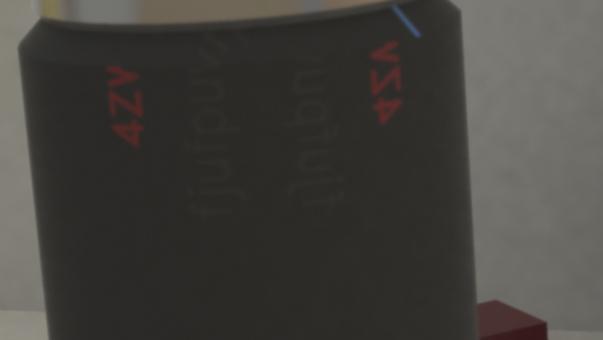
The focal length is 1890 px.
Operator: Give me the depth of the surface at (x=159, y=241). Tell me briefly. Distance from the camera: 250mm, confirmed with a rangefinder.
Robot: It's 250mm away.
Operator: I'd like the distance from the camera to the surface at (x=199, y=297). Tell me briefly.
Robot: It's 250mm away.
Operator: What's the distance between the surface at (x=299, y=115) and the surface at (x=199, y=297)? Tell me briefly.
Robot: I get 28mm.
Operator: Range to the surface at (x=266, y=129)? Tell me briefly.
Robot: 245mm from the camera.
